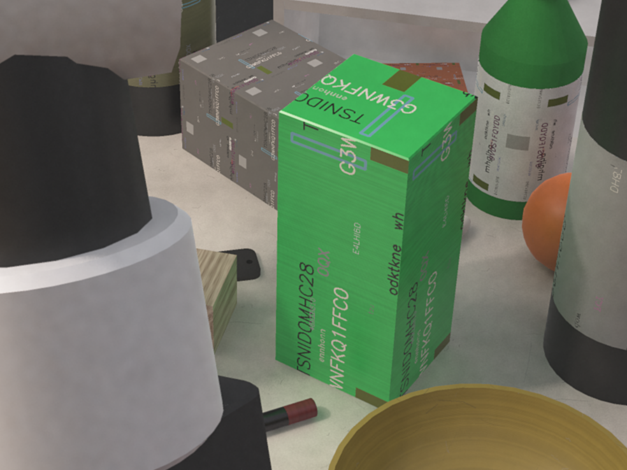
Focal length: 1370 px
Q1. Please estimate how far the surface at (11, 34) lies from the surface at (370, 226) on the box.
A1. 15.4 in

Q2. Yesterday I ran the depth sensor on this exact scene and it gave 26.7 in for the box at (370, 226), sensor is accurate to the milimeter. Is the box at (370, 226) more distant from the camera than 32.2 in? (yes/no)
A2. no

